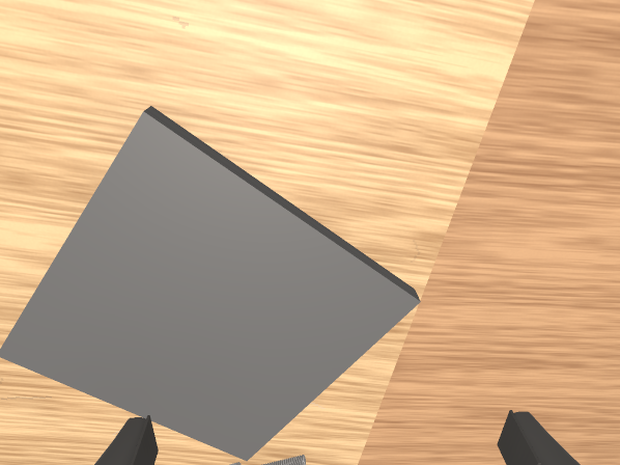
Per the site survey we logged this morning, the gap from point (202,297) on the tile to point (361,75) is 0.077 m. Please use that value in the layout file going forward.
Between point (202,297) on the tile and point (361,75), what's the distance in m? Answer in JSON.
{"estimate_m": 0.077}

